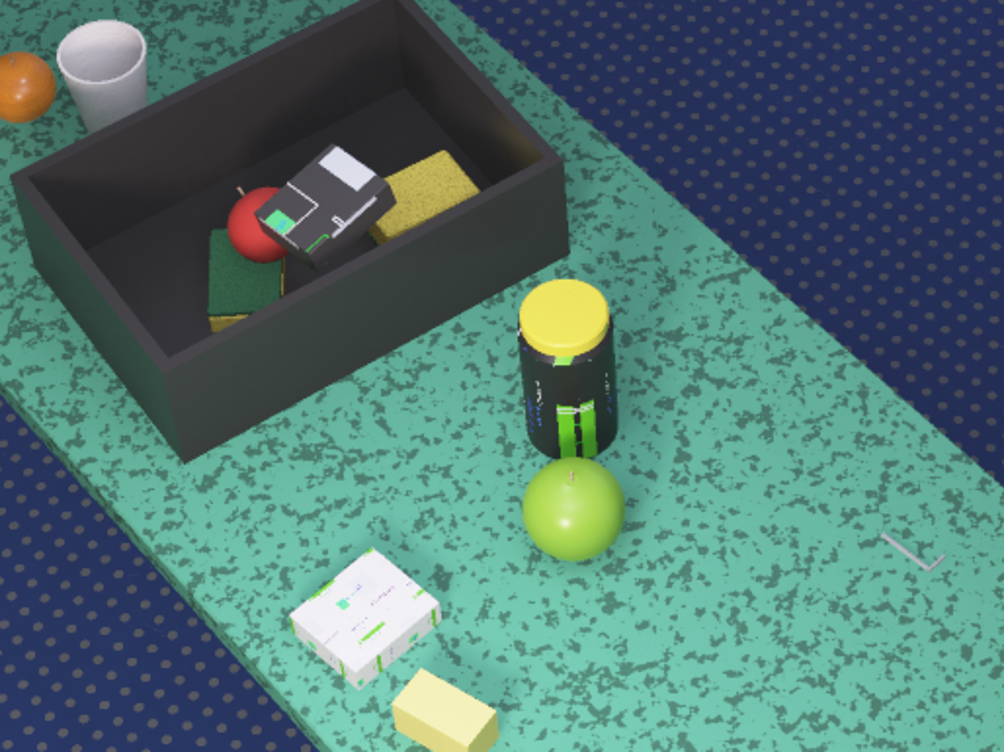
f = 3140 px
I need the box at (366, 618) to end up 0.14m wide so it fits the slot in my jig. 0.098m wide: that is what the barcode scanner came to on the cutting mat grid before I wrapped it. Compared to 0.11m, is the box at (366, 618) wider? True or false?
False.
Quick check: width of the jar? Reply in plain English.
0.07m wide.
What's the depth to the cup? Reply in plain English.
It's 2.79m away.
